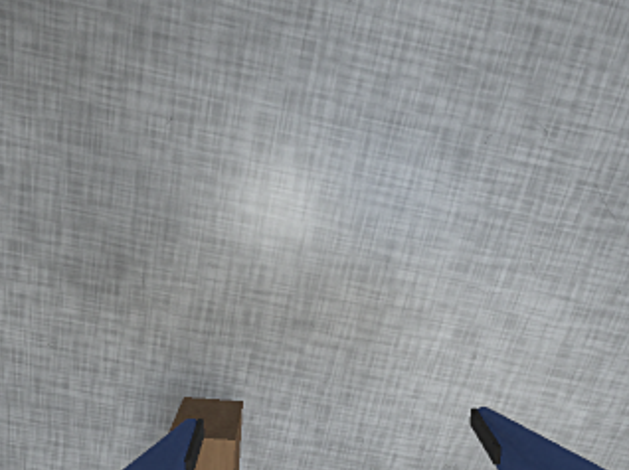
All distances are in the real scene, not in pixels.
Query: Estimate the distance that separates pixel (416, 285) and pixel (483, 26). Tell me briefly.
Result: It comes to 104 millimeters.
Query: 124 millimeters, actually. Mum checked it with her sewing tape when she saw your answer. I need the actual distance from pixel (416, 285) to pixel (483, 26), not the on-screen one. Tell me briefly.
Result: I get 124 millimeters.
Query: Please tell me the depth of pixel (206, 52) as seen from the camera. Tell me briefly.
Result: The camera is 222 millimeters from pixel (206, 52).
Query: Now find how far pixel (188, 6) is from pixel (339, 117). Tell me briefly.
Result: Straight line: 82 millimeters.
